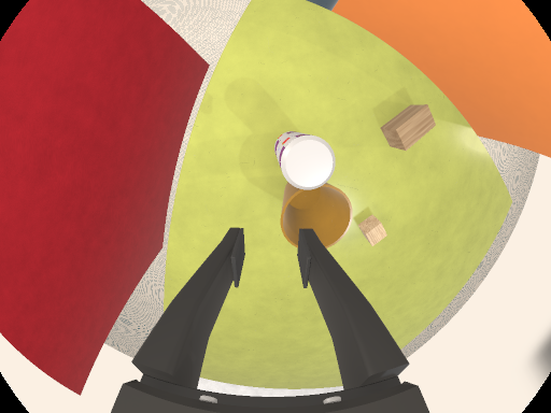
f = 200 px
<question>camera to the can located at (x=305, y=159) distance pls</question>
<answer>about 17.8 cm</answer>
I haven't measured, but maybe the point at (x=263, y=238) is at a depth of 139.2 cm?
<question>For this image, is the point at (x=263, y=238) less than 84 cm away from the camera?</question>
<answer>yes</answer>
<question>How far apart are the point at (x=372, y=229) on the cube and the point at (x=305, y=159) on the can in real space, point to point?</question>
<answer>about 22.6 cm</answer>
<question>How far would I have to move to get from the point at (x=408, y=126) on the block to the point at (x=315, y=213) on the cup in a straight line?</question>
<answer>about 20.9 cm</answer>
